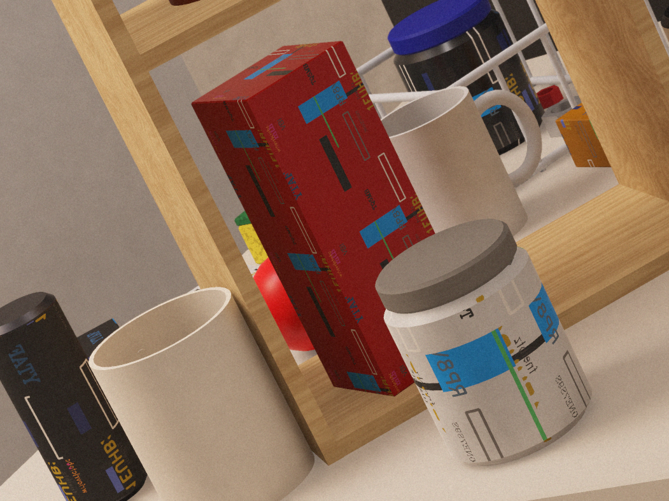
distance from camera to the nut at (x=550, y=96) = 1.85 m
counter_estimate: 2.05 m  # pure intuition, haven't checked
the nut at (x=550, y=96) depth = 1.85 m
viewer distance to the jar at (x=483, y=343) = 1.25 m
